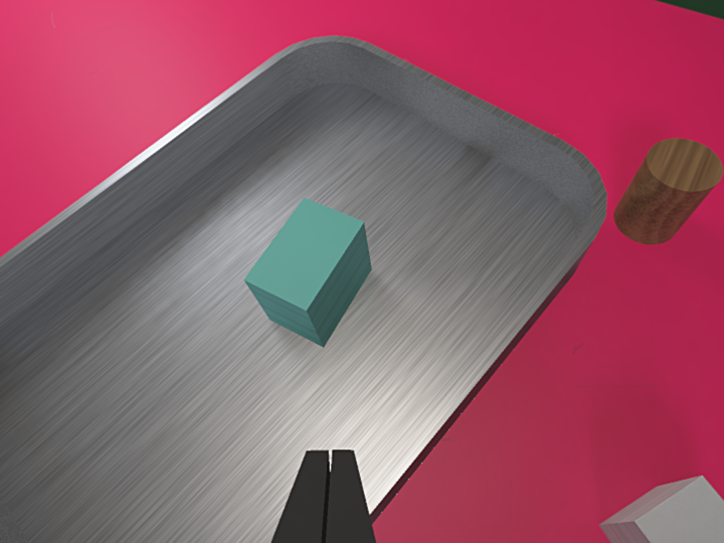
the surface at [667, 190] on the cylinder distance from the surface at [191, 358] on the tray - 230 mm.
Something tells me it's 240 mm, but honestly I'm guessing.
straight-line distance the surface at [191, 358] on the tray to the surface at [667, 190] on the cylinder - 230 mm.
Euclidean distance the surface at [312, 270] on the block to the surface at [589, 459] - 138 mm.
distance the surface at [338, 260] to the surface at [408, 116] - 138 mm.
